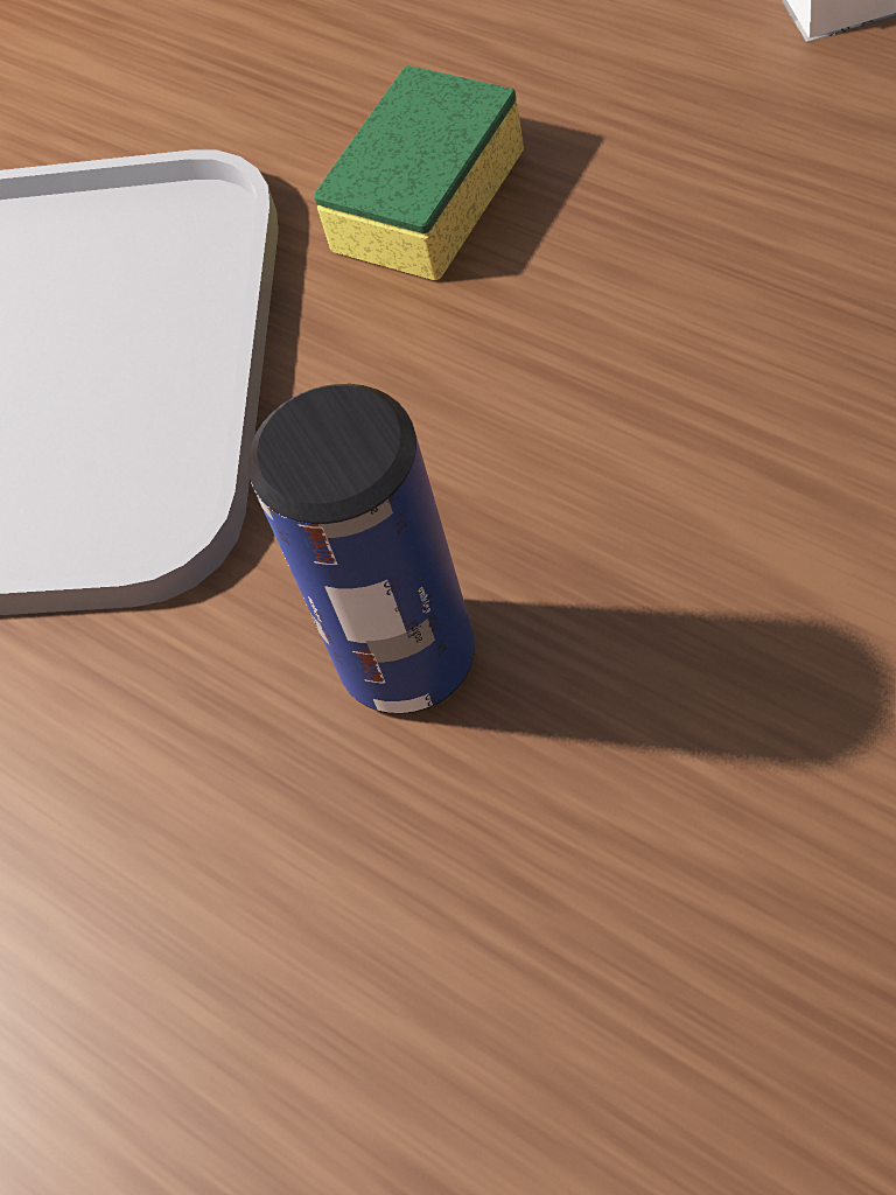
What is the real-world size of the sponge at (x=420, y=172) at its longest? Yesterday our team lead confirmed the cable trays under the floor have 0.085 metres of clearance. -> 0.096 metres
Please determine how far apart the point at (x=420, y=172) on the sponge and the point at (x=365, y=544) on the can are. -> 0.258 metres
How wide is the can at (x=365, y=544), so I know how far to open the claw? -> 0.051 metres
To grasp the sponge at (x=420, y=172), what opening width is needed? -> 0.065 metres
